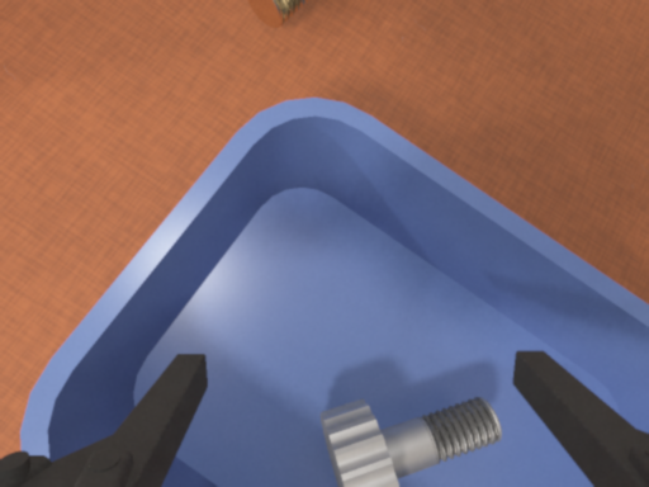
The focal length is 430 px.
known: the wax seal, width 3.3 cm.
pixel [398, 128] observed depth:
24 cm
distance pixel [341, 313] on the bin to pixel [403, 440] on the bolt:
6.4 cm
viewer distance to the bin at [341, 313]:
21.2 cm
